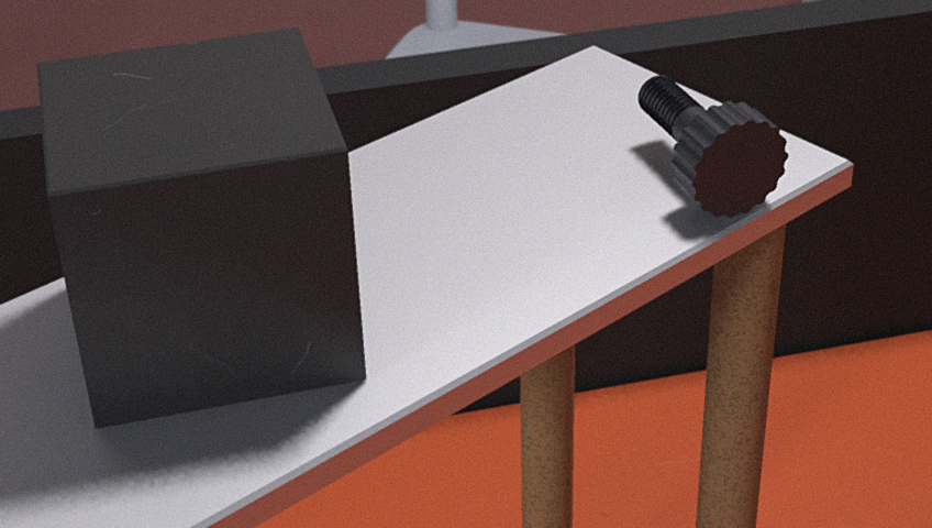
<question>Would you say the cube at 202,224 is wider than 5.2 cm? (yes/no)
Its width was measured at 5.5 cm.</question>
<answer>yes</answer>
